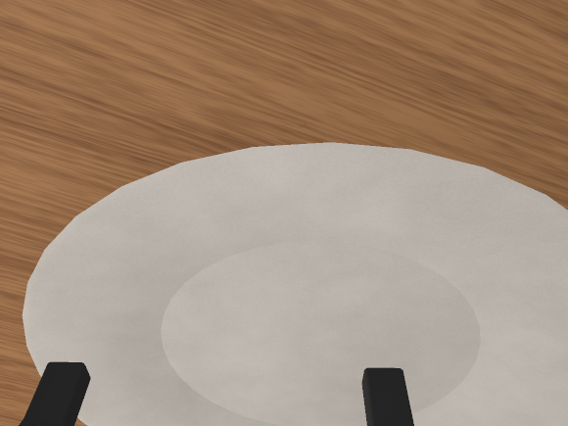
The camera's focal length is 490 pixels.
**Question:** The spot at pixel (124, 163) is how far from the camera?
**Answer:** 172 millimeters

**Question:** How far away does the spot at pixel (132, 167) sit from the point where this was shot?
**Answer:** 173 millimeters

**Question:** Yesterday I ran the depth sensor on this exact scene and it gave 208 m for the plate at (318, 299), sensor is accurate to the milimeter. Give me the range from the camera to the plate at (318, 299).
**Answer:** 208 m can't be right. It looks like about 208 millimeters.

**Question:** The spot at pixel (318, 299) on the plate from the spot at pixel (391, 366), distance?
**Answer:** 60 millimeters

